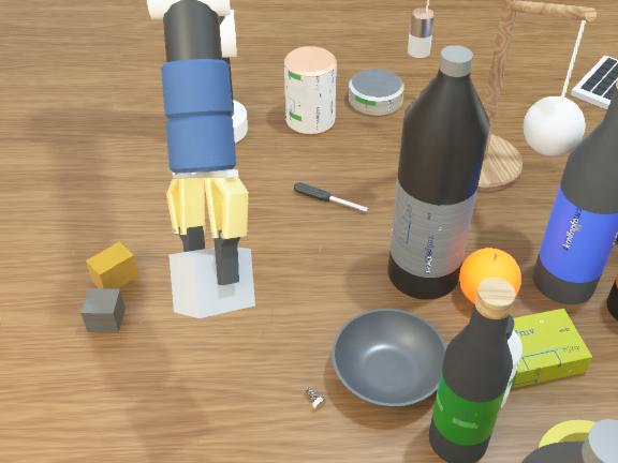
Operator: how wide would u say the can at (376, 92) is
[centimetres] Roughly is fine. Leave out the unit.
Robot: 8
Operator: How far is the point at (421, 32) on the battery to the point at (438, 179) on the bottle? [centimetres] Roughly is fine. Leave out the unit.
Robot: 18
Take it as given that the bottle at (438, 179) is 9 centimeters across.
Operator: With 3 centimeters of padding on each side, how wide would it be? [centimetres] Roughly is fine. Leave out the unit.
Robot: 15
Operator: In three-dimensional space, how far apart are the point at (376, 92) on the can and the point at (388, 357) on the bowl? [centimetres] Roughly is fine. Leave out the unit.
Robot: 48
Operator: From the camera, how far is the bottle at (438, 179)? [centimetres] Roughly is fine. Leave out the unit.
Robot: 80
